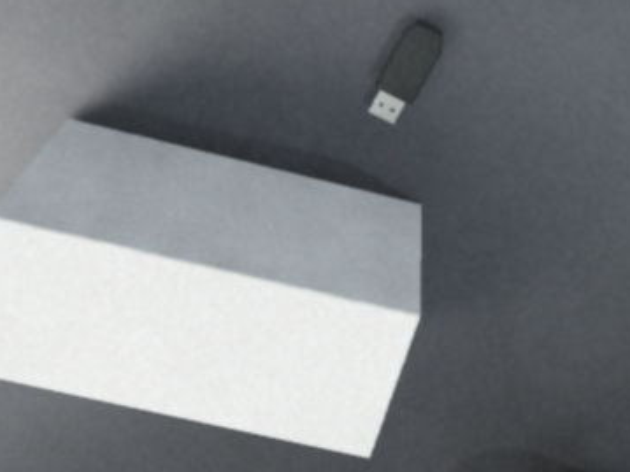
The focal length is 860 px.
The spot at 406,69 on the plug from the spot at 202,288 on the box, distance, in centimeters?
12.1 centimetres.
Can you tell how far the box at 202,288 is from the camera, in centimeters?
32.8 centimetres.
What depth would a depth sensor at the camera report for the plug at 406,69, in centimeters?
35.2 centimetres.
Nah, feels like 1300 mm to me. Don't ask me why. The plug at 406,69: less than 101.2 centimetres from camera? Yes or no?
Yes.
